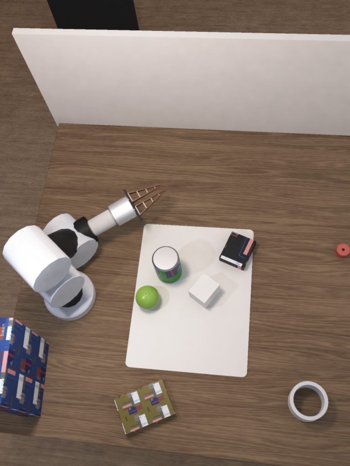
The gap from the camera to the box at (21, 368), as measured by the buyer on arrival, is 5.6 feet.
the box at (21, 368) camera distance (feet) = 5.6
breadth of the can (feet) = 0.3
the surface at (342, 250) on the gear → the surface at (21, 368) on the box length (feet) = 3.9
